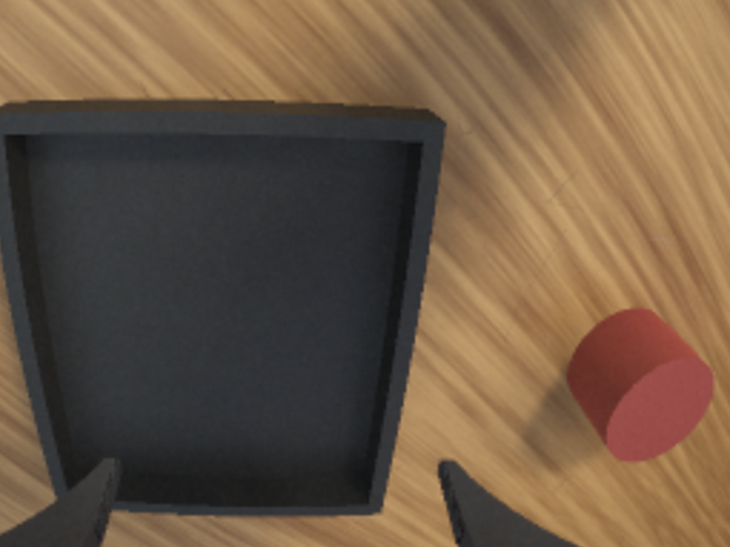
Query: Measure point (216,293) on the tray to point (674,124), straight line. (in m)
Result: Roughly 0.189 metres.
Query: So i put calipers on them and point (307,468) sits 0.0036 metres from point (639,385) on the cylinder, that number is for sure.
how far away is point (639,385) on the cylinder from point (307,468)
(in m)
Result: It looks closer to 0.144 metres, so I'd double-check that 0.0036 metres.
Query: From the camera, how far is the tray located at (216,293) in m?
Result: Roughly 0.213 metres.
